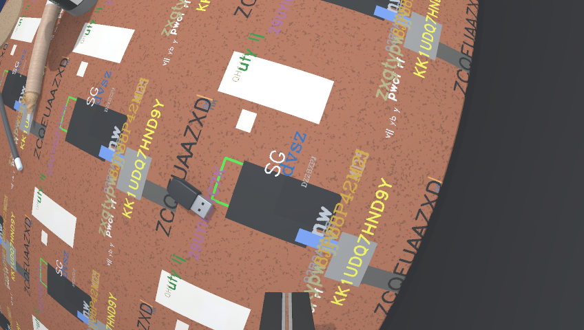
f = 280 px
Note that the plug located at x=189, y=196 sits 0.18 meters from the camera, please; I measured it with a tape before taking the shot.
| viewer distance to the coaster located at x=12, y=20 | 0.21 meters |
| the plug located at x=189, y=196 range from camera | 0.18 meters |
